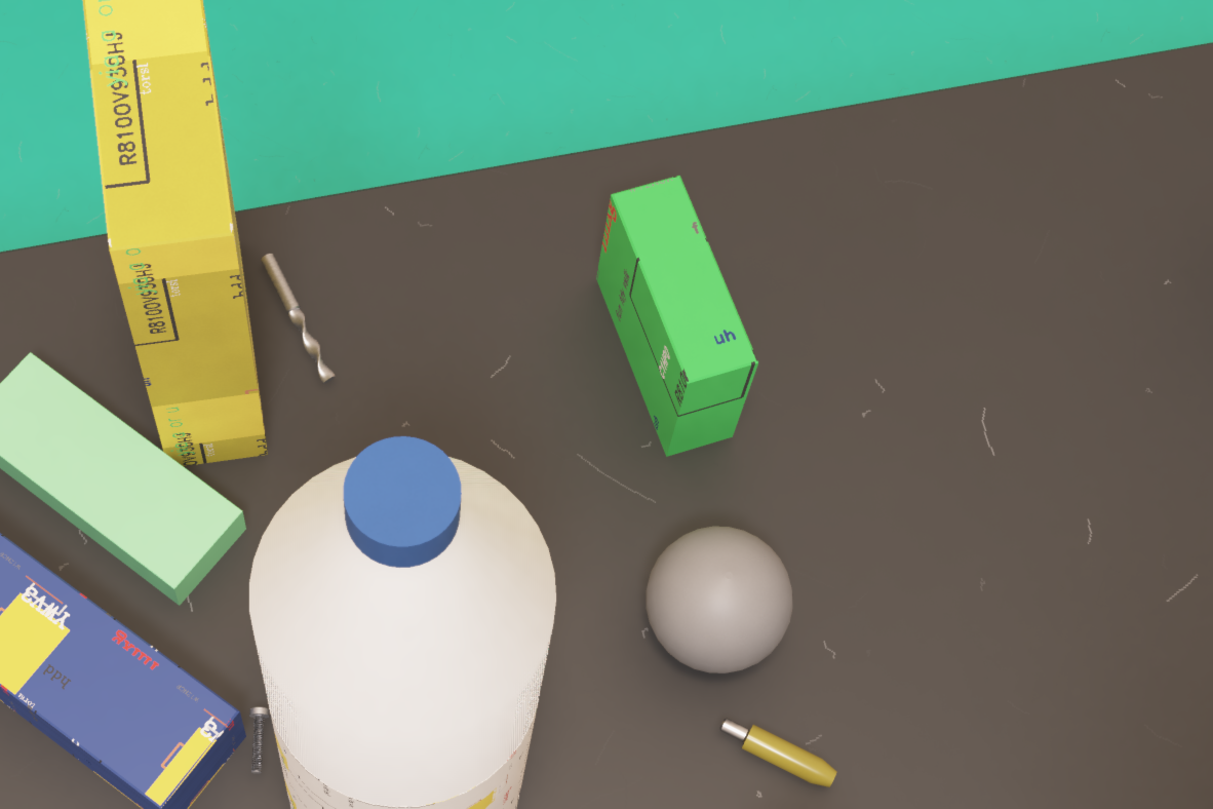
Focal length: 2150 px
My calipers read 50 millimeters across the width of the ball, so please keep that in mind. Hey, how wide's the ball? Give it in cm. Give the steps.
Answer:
Actual span ≈ 5.0 cm, as given
There's nothing to calculate: the width is 5.0 cm.
